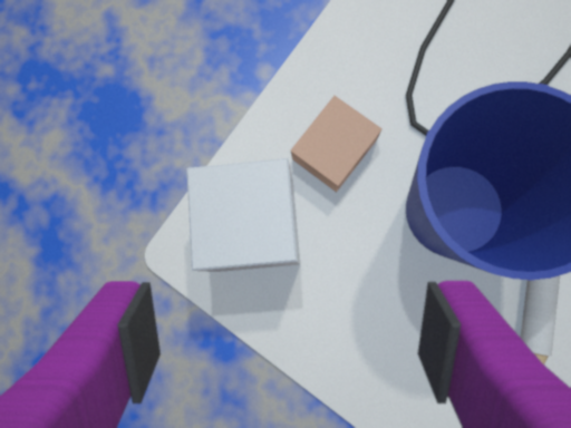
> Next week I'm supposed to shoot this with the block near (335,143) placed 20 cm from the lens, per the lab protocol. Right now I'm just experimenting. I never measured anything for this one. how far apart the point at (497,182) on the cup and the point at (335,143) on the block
About 9 cm
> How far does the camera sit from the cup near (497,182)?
About 24 cm
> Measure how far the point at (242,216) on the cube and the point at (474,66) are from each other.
About 17 cm
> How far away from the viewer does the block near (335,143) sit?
About 24 cm
